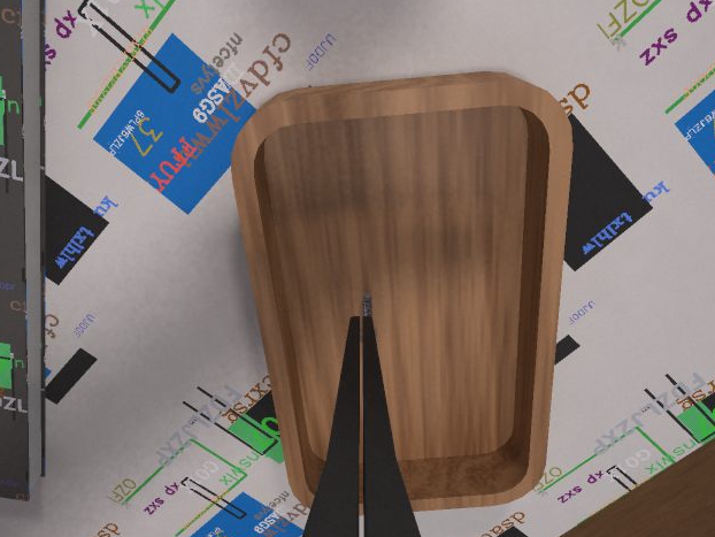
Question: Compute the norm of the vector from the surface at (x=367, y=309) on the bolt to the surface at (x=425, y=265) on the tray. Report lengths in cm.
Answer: I get 3.1 centimetres.

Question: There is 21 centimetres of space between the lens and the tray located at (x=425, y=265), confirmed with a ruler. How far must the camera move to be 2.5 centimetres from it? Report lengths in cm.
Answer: Going by the figure you gave, it's 18.5 centimetres.

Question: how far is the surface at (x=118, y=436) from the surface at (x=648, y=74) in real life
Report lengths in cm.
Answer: It comes to 25.5 centimetres.

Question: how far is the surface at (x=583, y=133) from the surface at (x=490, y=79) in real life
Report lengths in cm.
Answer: It comes to 5 centimetres.

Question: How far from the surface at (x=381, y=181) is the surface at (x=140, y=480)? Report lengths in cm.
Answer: I get 18.2 centimetres.

